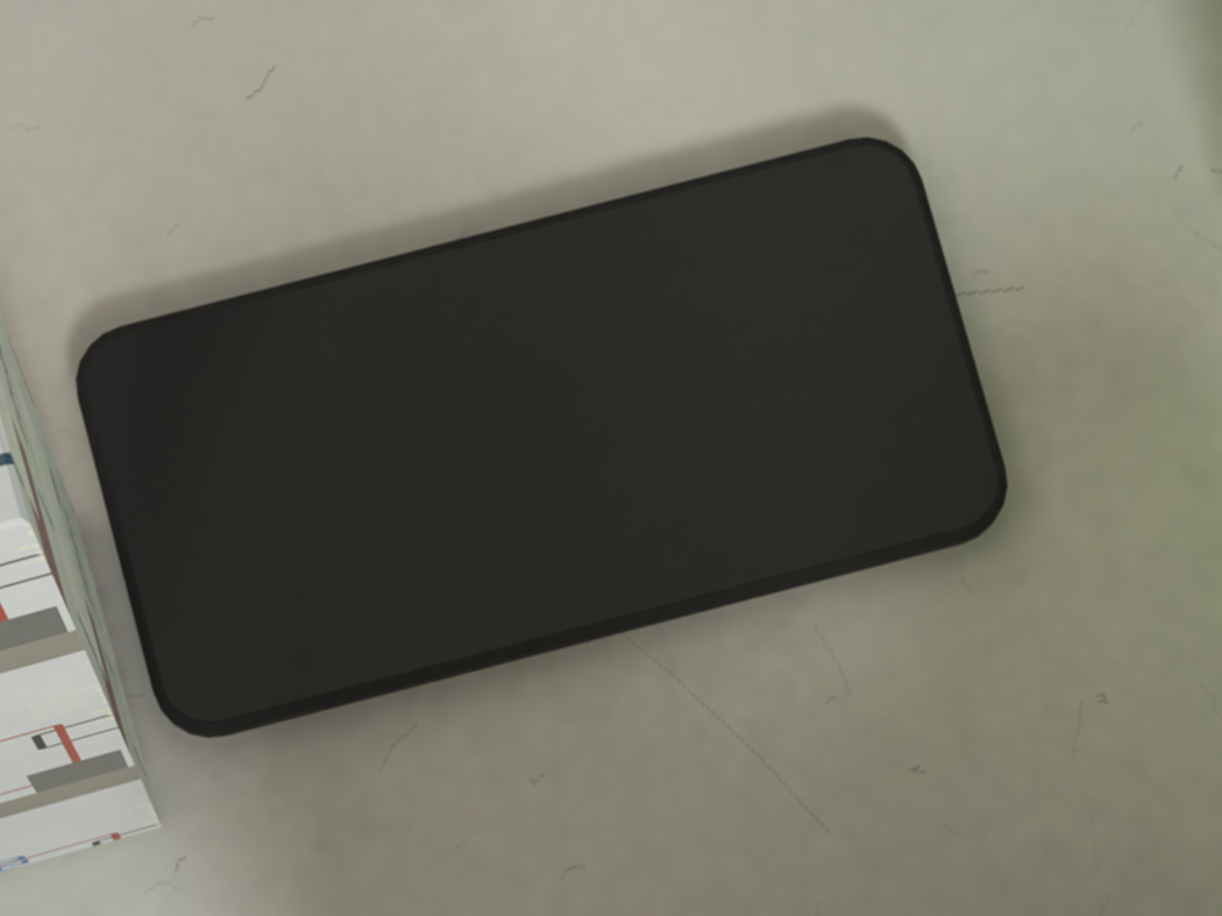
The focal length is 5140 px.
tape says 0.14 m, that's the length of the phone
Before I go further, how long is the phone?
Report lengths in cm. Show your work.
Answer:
Real size: about 14.0 cm (from the question)
There's nothing to calculate: the length is 14.0 cm.
